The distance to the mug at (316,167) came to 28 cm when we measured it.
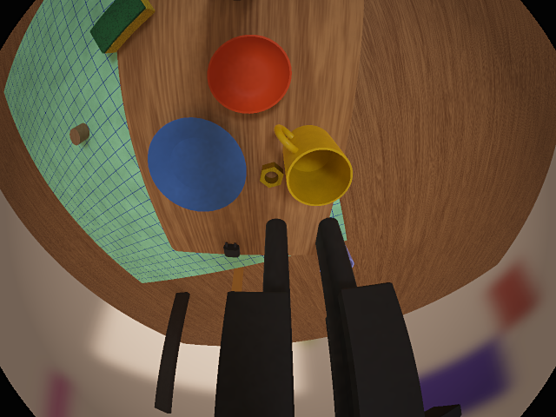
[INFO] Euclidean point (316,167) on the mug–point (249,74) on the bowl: 15.7 cm
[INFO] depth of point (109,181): 27.8 cm
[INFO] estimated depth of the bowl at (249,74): 19.6 cm
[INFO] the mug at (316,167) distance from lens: 28 cm
